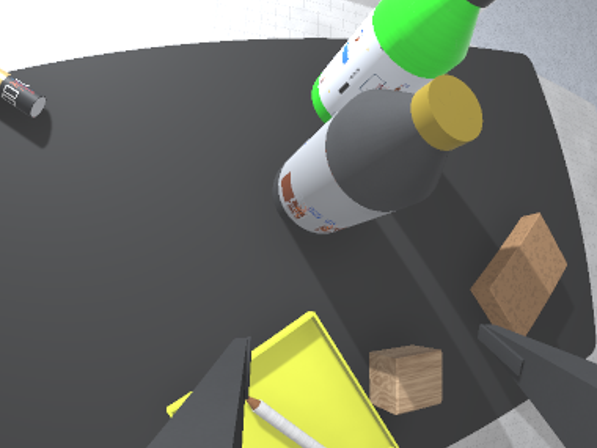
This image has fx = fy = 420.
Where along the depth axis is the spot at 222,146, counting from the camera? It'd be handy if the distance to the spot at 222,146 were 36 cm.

I'd say 29.9 cm.

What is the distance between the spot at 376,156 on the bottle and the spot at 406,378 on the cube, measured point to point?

~16.8 cm

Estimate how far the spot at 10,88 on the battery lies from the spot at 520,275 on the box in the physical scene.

The distance is about 44.5 cm.

